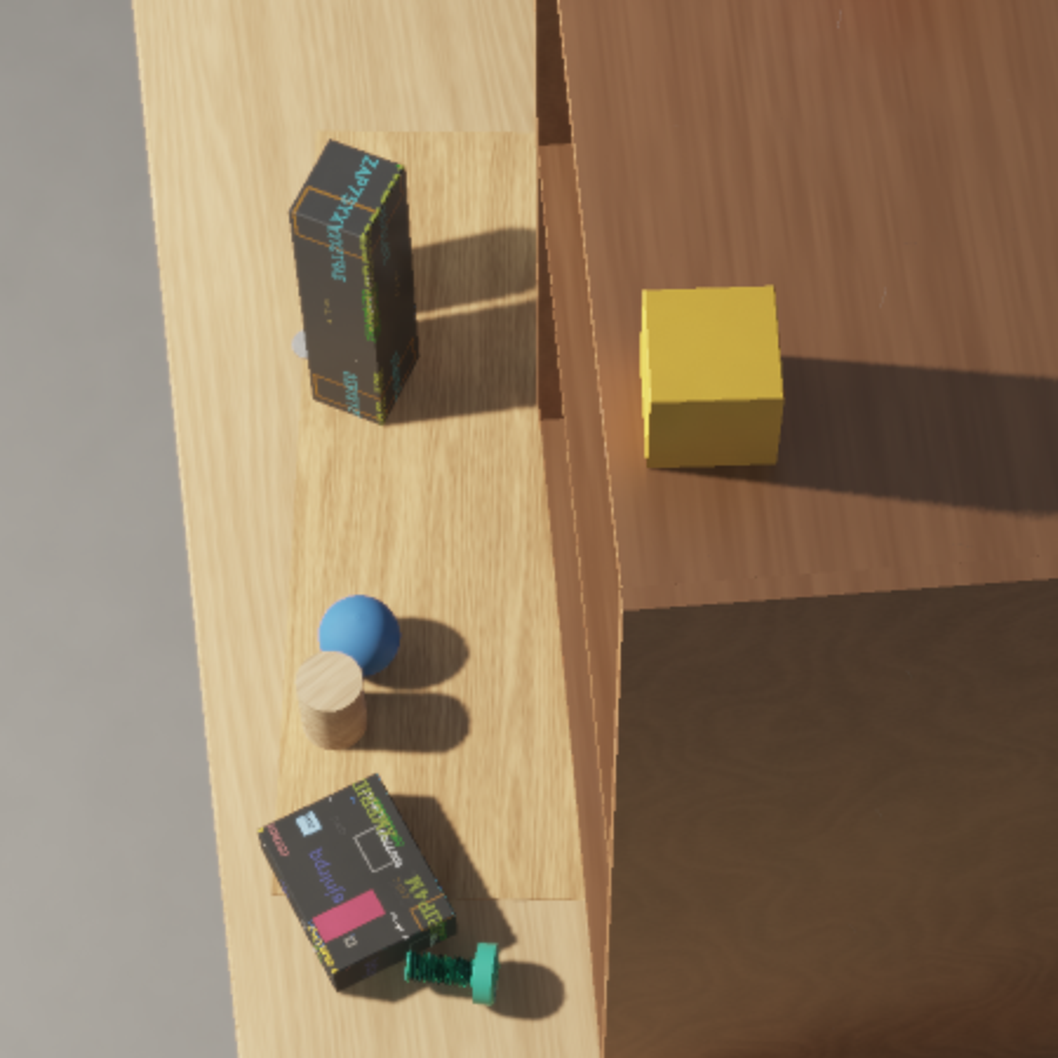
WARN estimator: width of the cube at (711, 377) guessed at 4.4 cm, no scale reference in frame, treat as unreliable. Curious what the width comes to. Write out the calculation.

Depth ≈ 110.5 cm
Opposite edges: (643, 379), (782, 374)
Size in the image = √((782 - 643)² + (379 - 374)²) = 139 px
Focal length ≈ 3210 px
Real size = depth × size in the image / focal length = 110.5 × 139 / 3210 = 4.8 cm
